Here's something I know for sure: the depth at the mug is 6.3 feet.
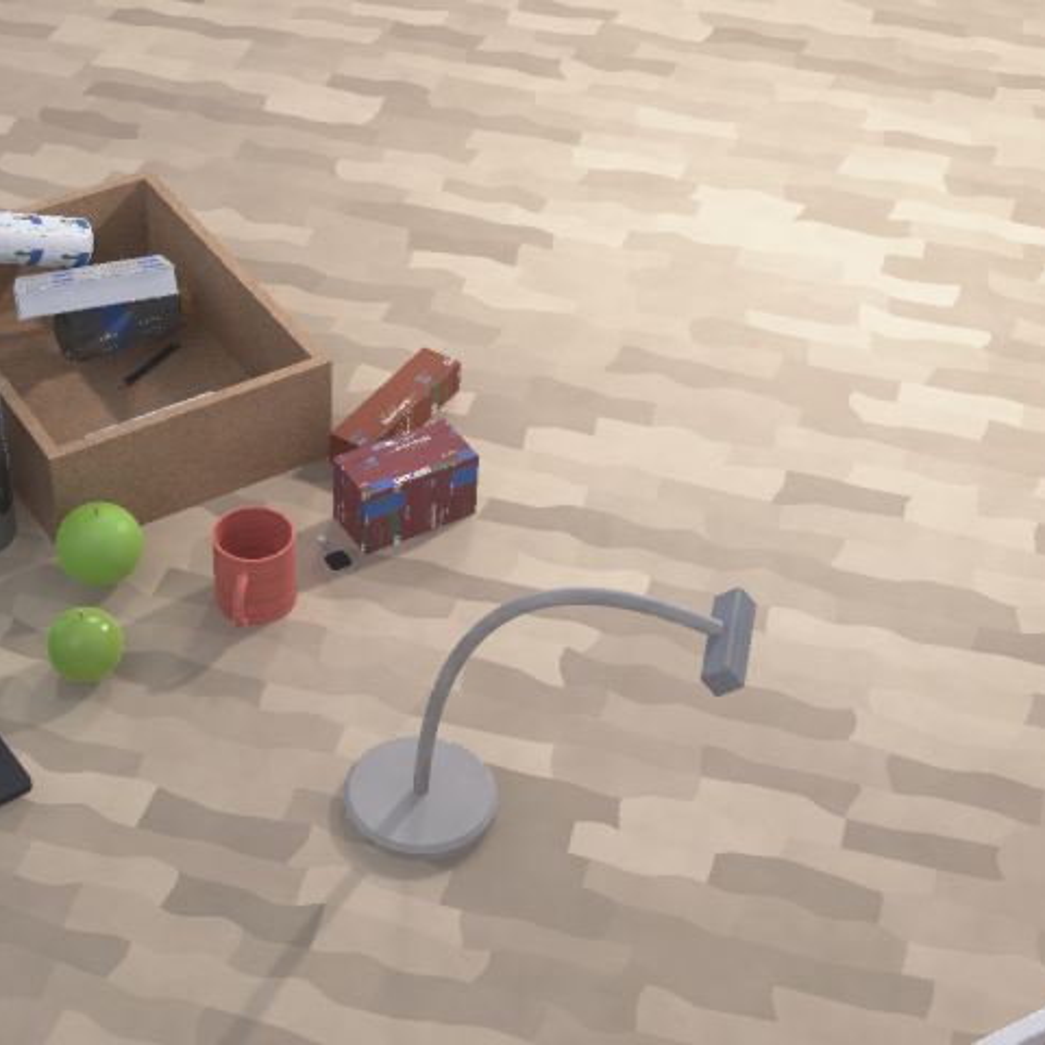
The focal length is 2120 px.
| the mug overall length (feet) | 0.4 |
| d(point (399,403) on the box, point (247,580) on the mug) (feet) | 1.1 |
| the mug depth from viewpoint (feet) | 6.3 |
